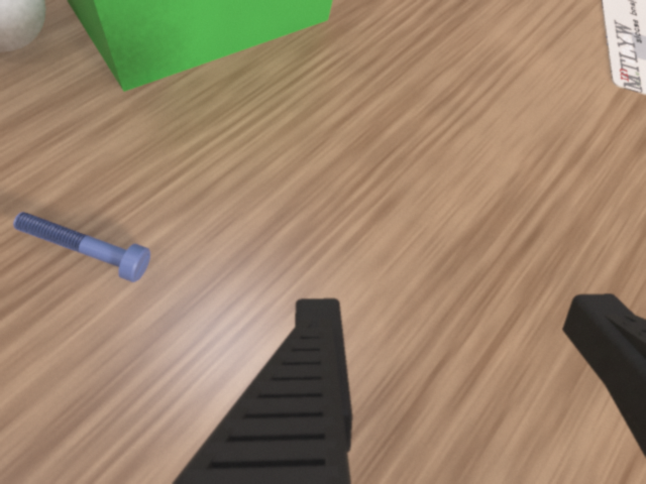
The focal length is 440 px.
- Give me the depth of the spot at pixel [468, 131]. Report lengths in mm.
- 189 millimeters
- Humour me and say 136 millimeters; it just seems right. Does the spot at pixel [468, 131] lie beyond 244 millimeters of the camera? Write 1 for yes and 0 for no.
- 0
